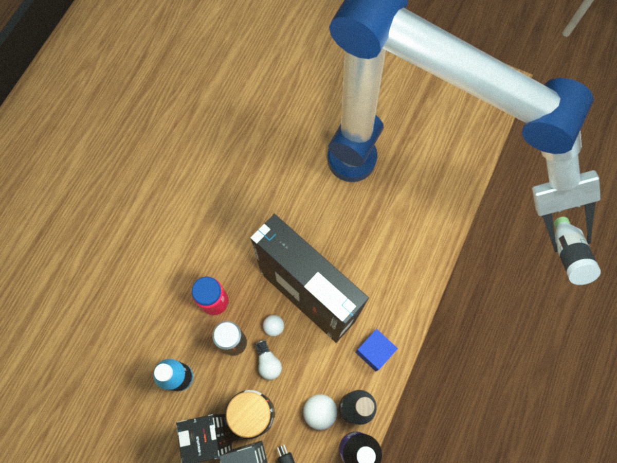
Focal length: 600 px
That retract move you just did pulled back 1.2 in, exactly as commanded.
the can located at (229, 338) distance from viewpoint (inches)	43.5
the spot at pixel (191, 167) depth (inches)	53.1
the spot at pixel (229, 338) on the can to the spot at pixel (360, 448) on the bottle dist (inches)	12
